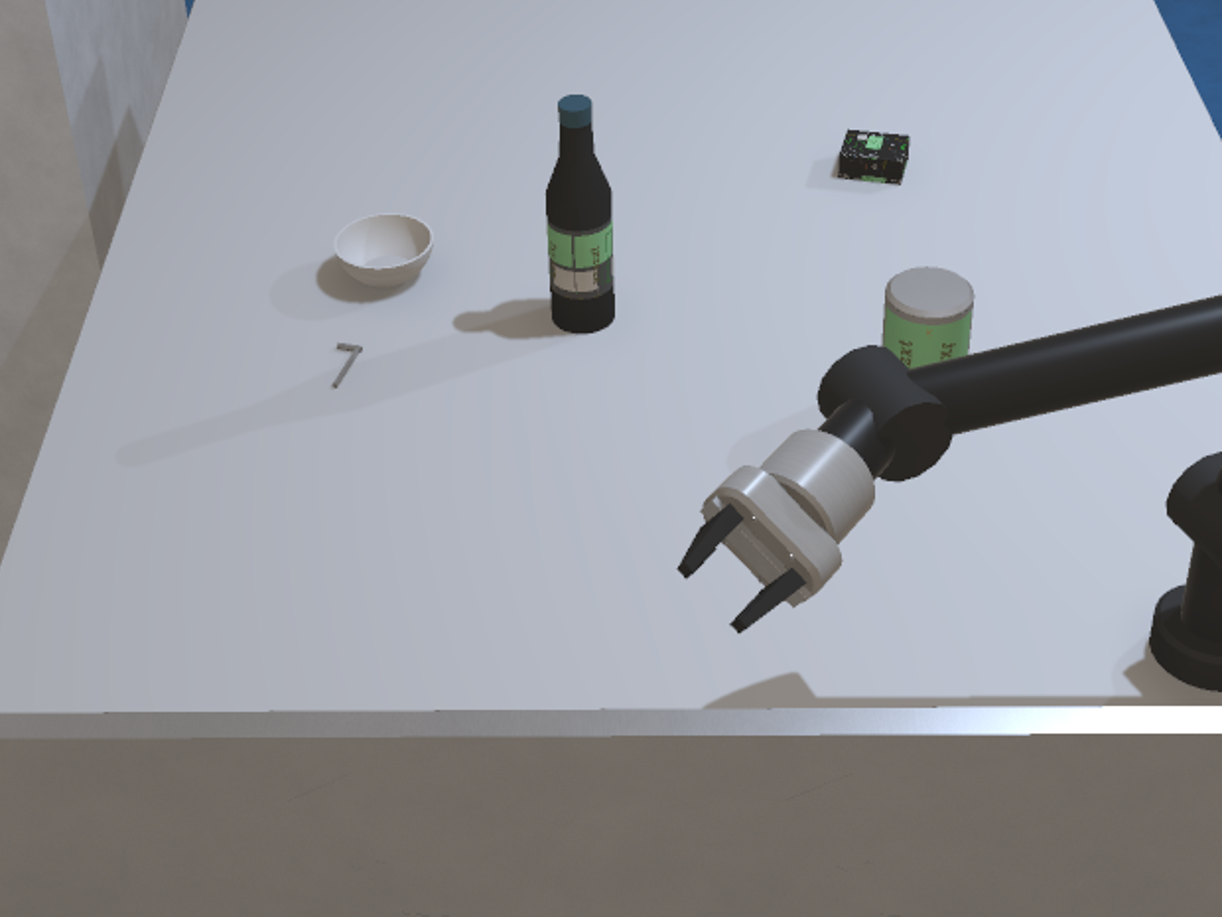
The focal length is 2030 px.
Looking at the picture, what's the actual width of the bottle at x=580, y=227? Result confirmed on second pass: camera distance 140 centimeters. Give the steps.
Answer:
Distance from the camera = 140.0 cm (as stated)
Opposite edges: (546, 215), (611, 213)
Apparent span = √((611 - 546)² + (215 - 213)²) = 65 px
Real span = distance from the camera · apparent span / focal length = 140.0 · 65 / 2030 = 4.5 cm
